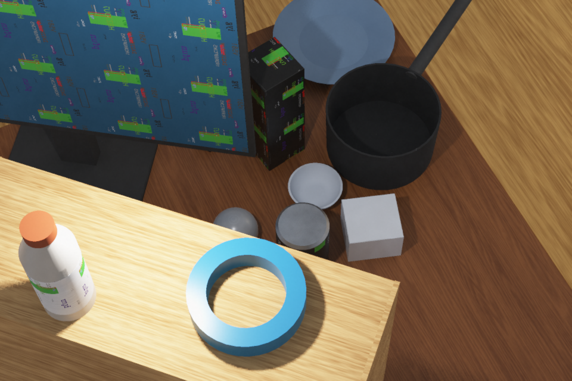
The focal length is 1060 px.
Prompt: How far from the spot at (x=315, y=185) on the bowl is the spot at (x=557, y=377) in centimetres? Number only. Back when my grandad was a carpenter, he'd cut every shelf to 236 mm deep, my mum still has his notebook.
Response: 44.7

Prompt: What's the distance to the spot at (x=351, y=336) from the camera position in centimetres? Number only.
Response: 100.3

